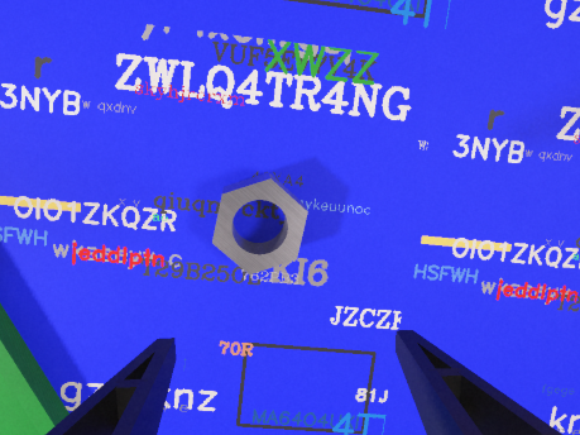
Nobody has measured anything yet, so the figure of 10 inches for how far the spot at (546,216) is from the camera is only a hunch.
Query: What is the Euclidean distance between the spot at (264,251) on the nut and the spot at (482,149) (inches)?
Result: 4.5
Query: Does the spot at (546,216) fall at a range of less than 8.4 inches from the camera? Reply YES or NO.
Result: NO.
